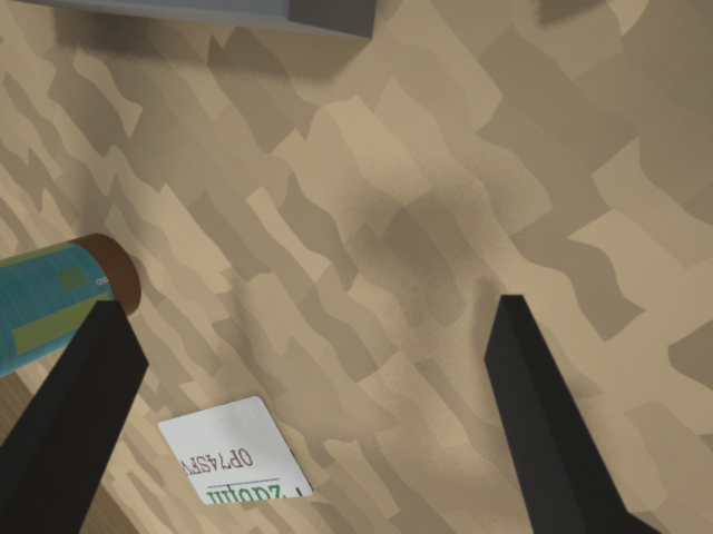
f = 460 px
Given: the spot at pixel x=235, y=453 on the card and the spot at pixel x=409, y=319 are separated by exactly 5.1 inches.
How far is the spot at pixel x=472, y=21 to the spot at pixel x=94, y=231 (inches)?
The straight-line distance between the spot at pixel x=472, y=21 and the spot at pixel x=94, y=231 is 7.7 inches.
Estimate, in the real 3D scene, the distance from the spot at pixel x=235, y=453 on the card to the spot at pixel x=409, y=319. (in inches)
A straight line from the spot at pixel x=235, y=453 on the card to the spot at pixel x=409, y=319 would be 5.1 inches long.
